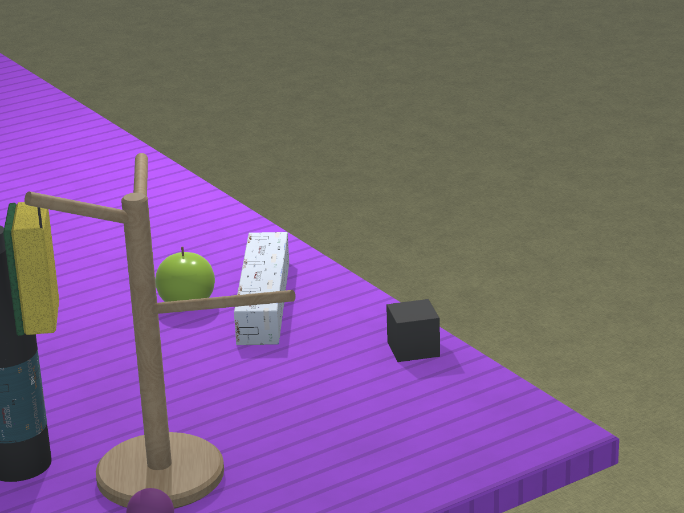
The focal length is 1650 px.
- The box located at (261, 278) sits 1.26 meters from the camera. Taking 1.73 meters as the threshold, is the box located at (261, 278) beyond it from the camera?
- no
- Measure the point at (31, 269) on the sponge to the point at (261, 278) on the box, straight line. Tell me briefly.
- 0.32 meters
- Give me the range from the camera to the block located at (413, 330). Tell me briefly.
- 1.18 meters.
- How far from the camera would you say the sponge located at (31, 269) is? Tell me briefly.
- Depth: 0.96 meters.
